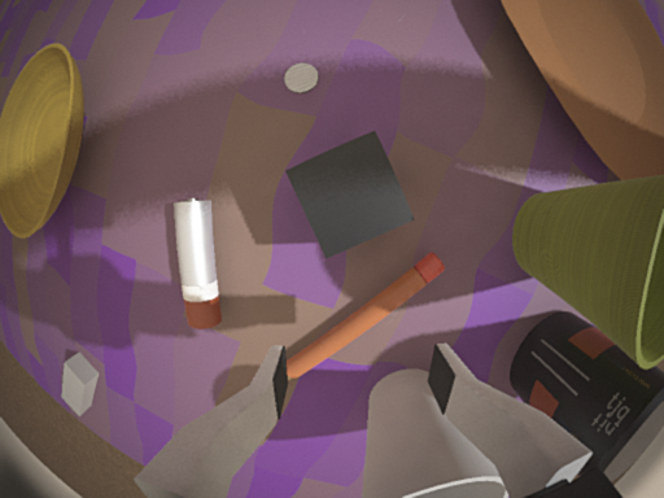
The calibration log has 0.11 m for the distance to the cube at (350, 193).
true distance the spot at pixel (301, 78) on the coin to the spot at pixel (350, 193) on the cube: 0.081 m
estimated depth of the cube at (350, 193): 0.11 m
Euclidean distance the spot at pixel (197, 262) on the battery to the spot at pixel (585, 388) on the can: 0.222 m
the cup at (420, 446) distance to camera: 0.097 m
